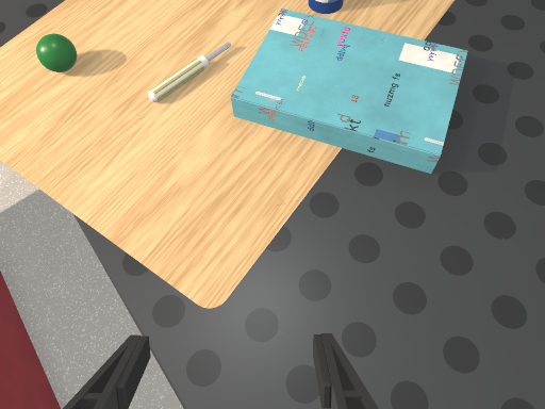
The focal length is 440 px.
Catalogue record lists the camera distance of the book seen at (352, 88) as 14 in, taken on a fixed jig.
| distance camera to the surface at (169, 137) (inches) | 15 |
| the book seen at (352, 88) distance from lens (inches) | 14 |
